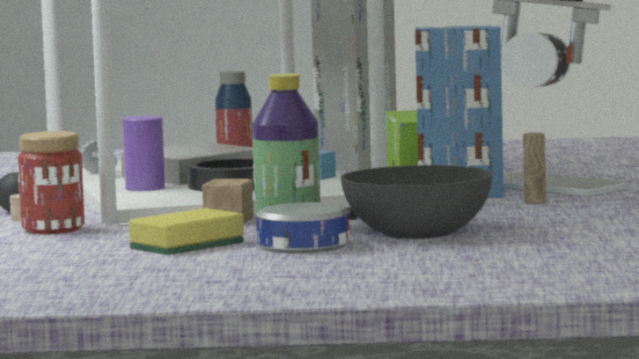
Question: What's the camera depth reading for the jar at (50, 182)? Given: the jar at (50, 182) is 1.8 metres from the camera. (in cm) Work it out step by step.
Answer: Distance ≈ 180.0 cm, as given
No estimate is needed, so the answer is 180.0 cm.
